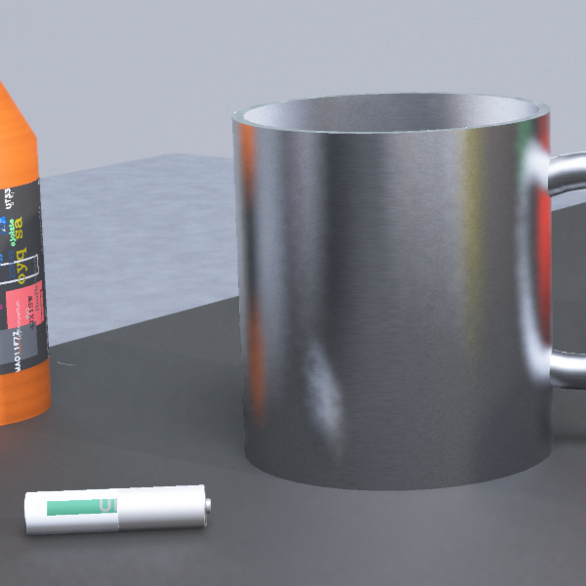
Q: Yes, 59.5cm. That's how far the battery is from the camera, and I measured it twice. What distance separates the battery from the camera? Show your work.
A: Depth = 59.5 cm, as given
There's nothing to calculate: the depth is 59.5 cm.
